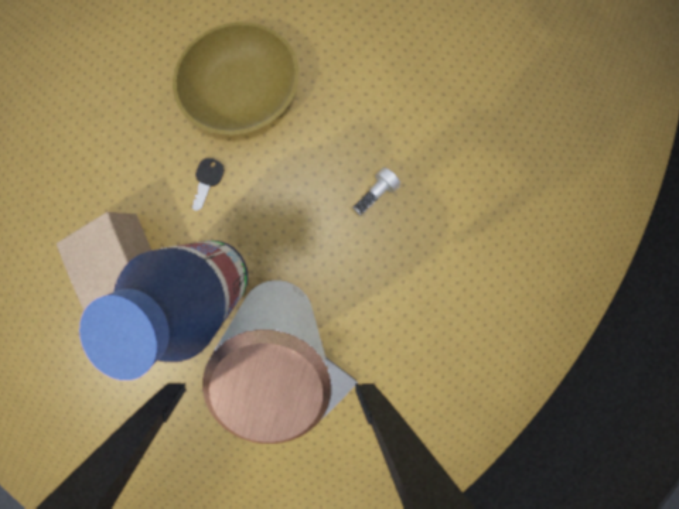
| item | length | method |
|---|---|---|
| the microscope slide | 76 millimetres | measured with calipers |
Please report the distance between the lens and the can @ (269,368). About 128 millimetres
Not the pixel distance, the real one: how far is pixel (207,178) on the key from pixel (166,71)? About 101 millimetres
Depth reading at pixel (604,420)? About 362 millimetres
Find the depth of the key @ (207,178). About 243 millimetres
